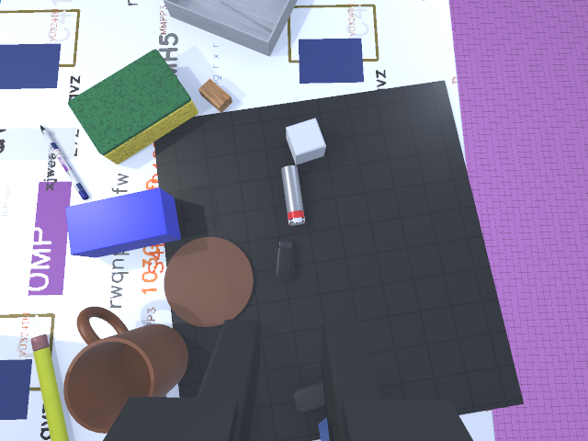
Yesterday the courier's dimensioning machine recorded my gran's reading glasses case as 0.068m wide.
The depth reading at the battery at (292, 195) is 0.394m.
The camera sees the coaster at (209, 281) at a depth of 0.393m.
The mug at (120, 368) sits 0.376m from the camera.
